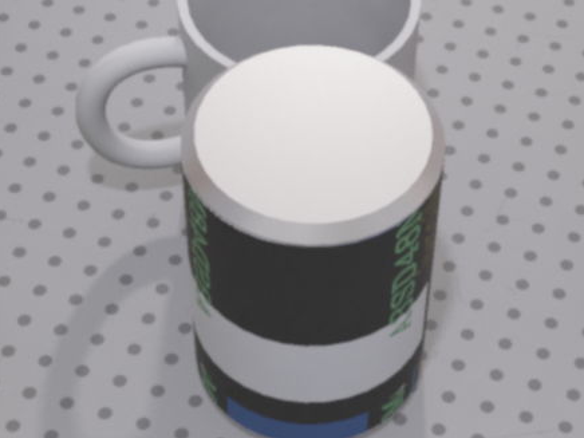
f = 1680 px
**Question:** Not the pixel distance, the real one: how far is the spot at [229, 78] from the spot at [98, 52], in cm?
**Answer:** 17cm.

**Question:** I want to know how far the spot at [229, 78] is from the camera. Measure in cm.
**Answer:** 47.9cm.

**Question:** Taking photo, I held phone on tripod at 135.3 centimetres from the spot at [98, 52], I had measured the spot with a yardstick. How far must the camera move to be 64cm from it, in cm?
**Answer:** 71.3cm.

